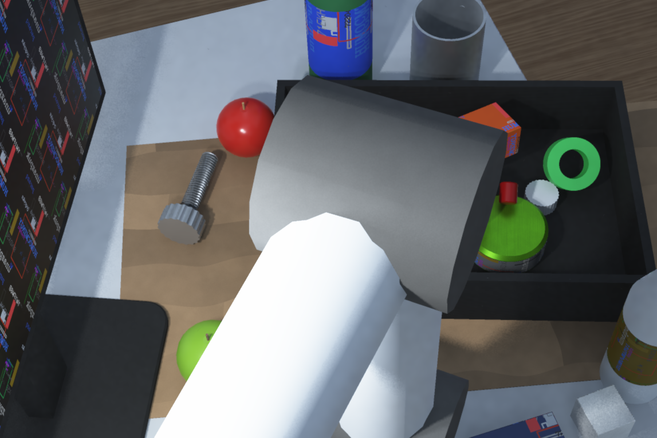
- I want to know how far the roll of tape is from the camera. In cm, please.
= 110.2
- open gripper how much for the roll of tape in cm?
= 6.1
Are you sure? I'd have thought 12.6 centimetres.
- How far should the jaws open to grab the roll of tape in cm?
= 6.1
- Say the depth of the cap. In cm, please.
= 110.8
